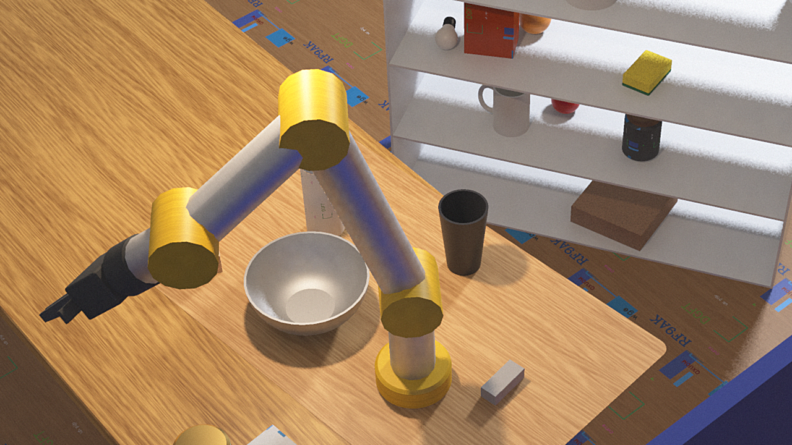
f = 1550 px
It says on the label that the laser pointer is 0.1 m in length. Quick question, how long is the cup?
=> Approx. 0.12 m.
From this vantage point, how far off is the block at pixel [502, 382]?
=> Approx. 1.92 m.
